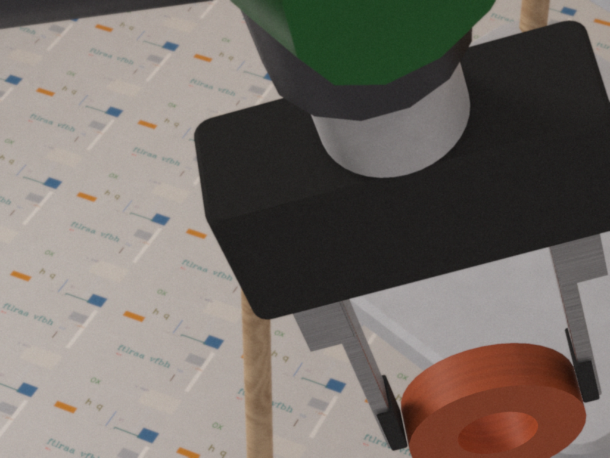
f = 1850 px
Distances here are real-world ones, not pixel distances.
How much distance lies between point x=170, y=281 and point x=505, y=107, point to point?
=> 172 cm
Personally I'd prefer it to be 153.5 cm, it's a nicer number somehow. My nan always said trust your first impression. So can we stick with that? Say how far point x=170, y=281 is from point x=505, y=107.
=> 172 cm
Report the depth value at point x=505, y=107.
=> 56.5 cm
